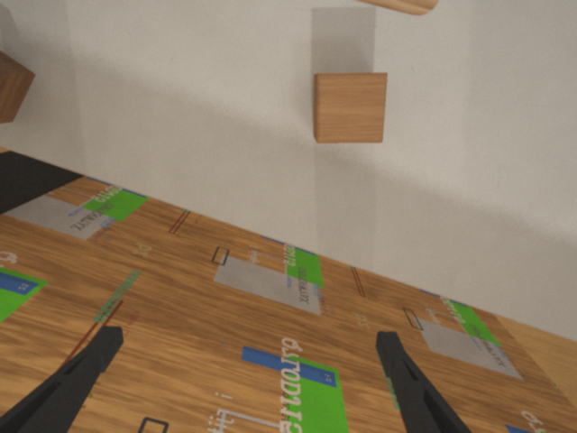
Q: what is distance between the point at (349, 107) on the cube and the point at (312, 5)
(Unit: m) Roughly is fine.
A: 0.07
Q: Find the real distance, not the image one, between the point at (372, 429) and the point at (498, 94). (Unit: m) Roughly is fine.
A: 0.31
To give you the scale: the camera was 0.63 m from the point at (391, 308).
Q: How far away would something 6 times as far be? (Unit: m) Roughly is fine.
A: 3.78
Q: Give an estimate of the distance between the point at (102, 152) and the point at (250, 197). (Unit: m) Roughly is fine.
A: 0.11
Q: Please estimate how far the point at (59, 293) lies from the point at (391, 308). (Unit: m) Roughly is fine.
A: 0.48
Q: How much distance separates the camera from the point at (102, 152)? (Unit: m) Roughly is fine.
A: 0.27
